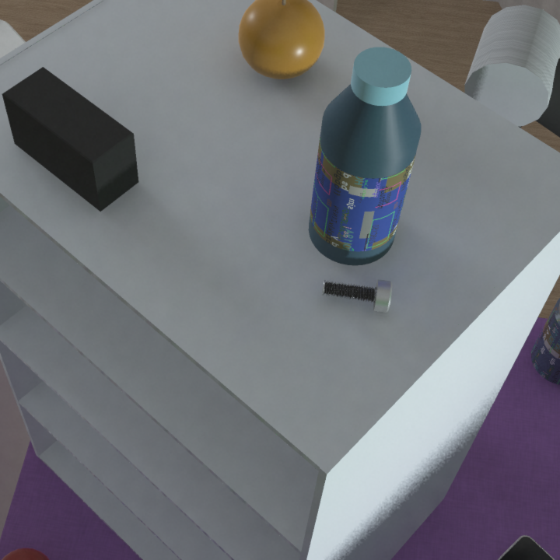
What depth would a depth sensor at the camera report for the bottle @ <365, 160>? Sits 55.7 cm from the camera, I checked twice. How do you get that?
Distance from the camera = 55.7 cm (your figure)
No estimate is needed, so the answer is 55.7 cm.
